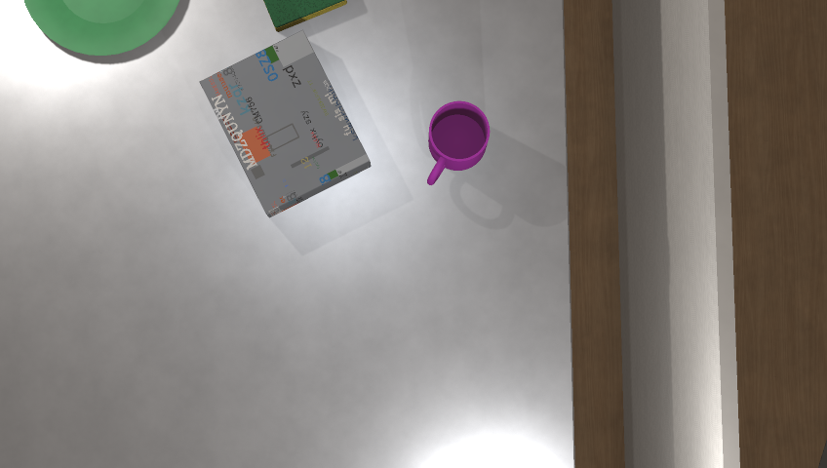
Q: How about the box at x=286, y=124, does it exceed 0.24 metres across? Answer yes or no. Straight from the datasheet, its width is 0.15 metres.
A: no
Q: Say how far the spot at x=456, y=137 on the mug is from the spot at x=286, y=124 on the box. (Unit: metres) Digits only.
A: 0.23
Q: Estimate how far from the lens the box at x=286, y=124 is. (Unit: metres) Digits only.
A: 2.26
